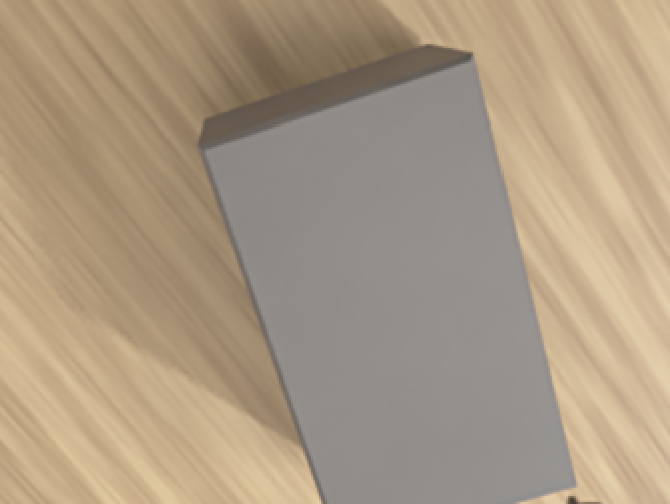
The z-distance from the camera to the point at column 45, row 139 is 0.218 metres.
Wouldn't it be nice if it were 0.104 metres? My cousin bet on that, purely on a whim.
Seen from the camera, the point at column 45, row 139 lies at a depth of 0.218 metres.
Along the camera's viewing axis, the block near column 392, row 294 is 0.192 metres out.
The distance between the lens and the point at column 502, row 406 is 0.204 metres.
